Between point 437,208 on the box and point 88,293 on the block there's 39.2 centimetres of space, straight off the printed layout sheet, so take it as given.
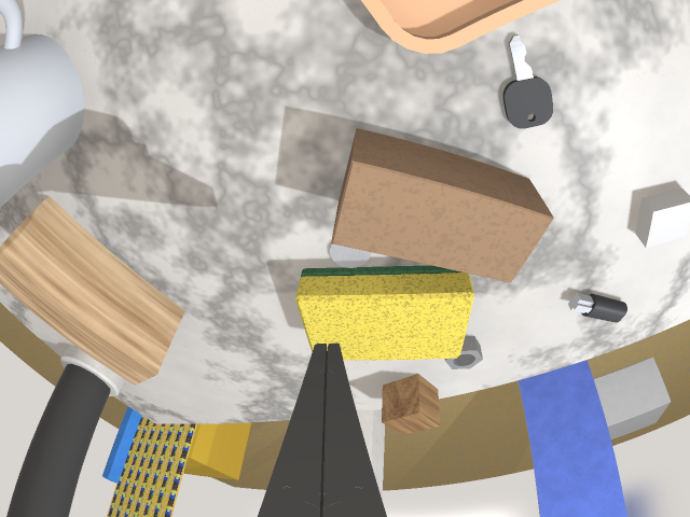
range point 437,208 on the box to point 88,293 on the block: 39.2 centimetres
